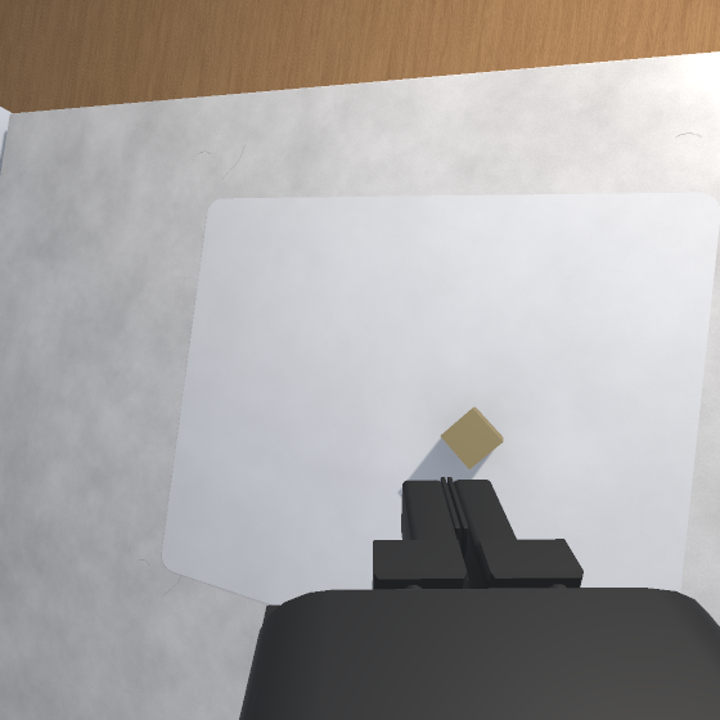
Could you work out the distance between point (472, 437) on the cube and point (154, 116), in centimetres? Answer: 37.3 centimetres
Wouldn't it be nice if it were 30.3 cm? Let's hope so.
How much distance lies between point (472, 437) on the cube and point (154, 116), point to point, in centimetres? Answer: 37.3 centimetres
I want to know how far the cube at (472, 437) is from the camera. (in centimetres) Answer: 24.9 centimetres
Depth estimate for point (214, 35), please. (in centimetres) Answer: 117 centimetres
